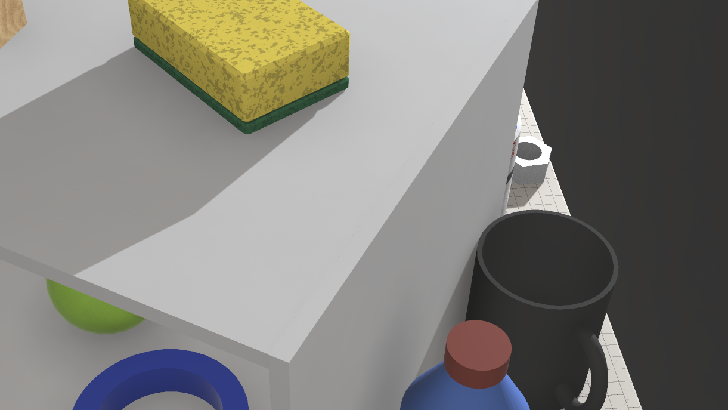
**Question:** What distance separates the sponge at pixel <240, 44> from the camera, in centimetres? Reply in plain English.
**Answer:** The z-distance from the camera to the sponge at pixel <240, 44> is 42.8 centimetres.

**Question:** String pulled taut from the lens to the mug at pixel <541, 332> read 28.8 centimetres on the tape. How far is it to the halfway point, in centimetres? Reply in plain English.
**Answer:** That would be 14.4 centimetres.

